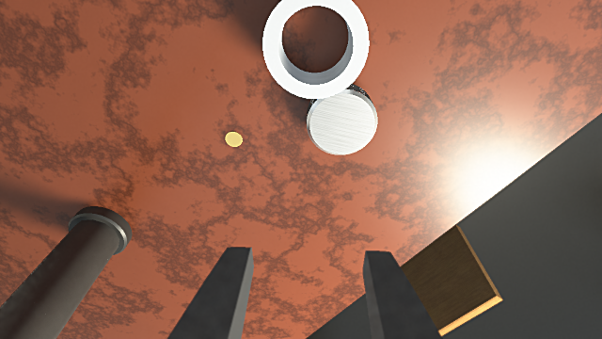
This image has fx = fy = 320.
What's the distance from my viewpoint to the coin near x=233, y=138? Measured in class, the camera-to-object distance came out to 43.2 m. 43.2 m can't be right. It looks like about 43.2 cm.
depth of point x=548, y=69 37.8 cm
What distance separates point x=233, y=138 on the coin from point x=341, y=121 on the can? 14.9 cm
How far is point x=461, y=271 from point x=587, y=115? 124.6 cm
